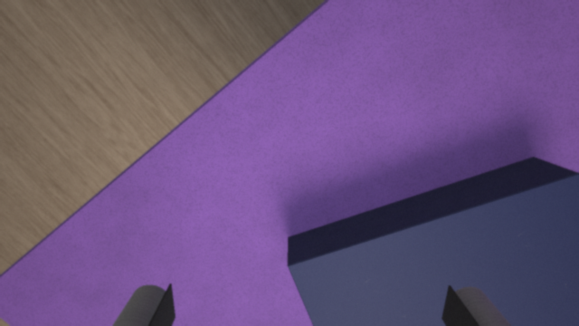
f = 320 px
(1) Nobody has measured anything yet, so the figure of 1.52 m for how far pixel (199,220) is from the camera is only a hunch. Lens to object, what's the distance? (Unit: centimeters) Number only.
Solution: 27.3
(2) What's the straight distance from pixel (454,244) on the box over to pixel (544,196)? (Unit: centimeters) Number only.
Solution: 6.8
